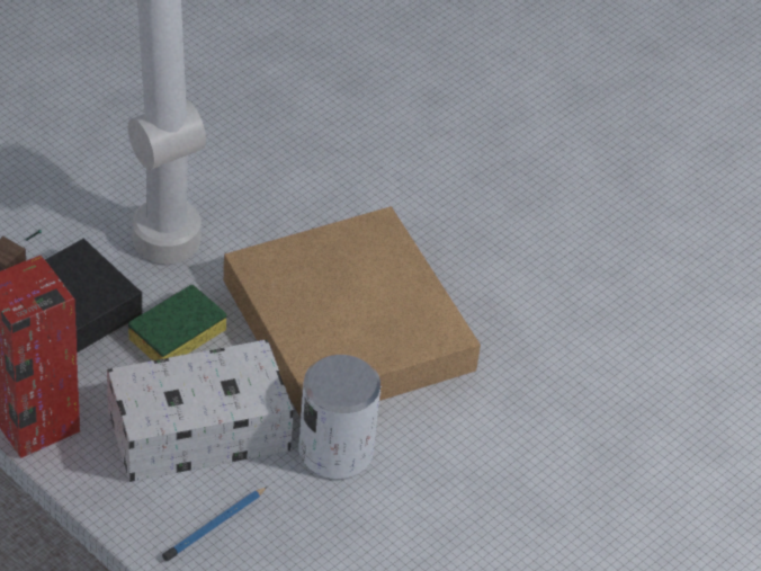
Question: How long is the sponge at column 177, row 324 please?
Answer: 0.09 meters

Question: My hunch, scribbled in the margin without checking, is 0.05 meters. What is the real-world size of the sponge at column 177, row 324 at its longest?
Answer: 0.09 meters

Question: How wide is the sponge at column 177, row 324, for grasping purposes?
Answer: 0.06 meters

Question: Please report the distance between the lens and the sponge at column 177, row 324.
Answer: 2.34 meters

